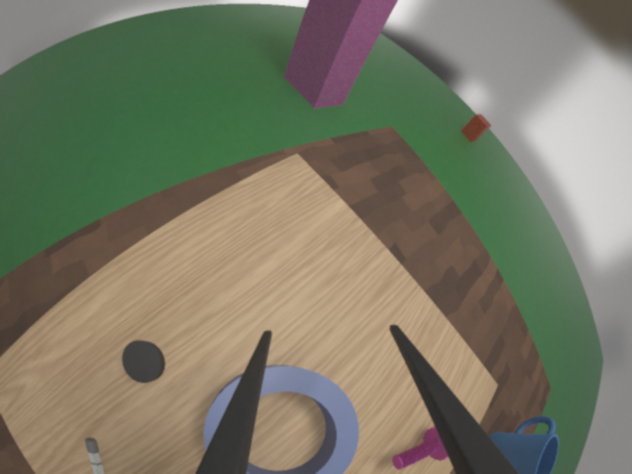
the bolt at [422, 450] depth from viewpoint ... 15.1cm
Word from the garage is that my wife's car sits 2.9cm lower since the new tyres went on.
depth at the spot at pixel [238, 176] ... 24.4cm
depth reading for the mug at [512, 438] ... 16.2cm
